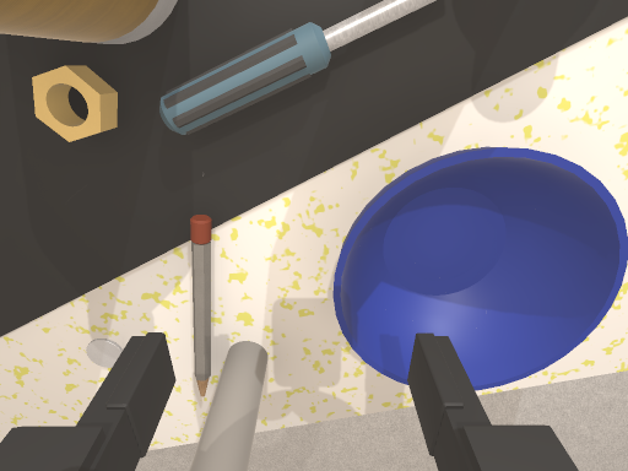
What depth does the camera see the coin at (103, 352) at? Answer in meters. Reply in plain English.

Seen from the camera, the coin at (103, 352) lies at a depth of 0.215 metres.

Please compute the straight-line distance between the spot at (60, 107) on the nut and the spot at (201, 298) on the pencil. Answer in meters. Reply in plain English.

A straight line from the spot at (60, 107) on the nut to the spot at (201, 298) on the pencil would be 0.106 metres long.

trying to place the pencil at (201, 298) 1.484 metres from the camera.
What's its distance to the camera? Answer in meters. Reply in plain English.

The pencil at (201, 298) has a depth from the camera of 0.186 metres.

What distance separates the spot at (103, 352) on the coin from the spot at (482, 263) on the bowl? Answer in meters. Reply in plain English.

The distance from the spot at (103, 352) on the coin to the spot at (482, 263) on the bowl is 0.223 metres.

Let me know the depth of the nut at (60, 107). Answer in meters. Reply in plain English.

The nut at (60, 107) is at a depth of 0.149 metres.

